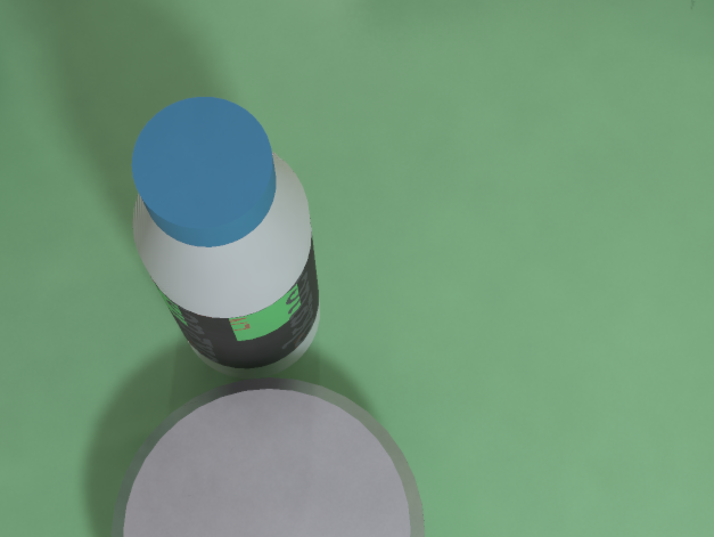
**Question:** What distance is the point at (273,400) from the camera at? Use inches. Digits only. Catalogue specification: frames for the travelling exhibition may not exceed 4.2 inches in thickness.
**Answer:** 13.6

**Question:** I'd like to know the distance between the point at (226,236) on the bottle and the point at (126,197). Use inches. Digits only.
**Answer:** 5.3

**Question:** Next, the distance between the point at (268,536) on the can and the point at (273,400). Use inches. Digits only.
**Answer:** 1.4

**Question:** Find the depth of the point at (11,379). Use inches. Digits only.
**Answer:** 15.1

